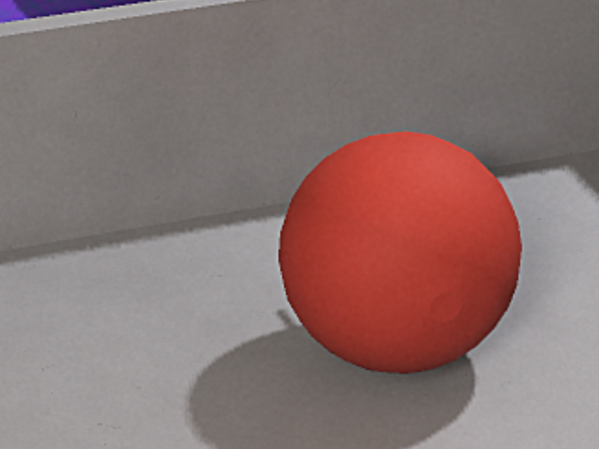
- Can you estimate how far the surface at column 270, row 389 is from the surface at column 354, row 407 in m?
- About 0.025 m
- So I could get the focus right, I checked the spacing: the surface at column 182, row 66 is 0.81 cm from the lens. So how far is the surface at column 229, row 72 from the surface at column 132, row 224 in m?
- About 0.057 m
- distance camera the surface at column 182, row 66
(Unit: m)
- About 0.81 m, going by the photo. Is 0.81 cm a typo?
